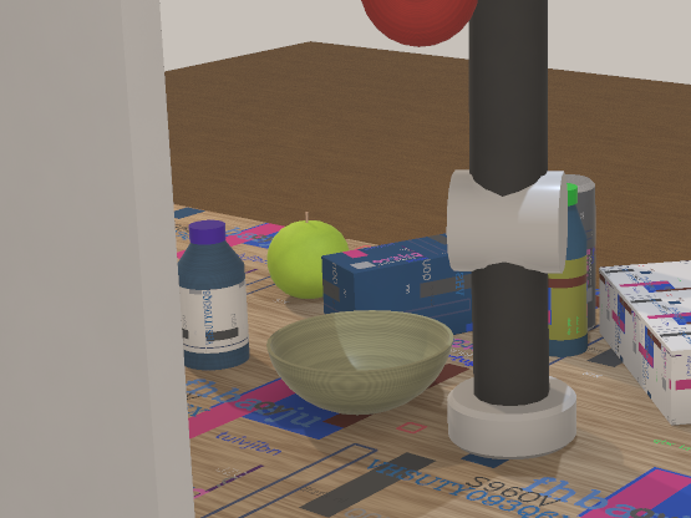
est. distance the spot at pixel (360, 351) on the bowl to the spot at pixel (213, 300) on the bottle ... 12.9 cm
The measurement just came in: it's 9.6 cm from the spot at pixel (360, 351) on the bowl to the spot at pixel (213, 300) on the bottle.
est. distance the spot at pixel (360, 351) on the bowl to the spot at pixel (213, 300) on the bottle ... 9.6 cm
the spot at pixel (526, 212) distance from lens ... 89.2 cm
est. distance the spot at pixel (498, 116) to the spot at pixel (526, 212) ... 5.2 cm
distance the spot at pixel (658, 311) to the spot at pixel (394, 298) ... 17.7 cm
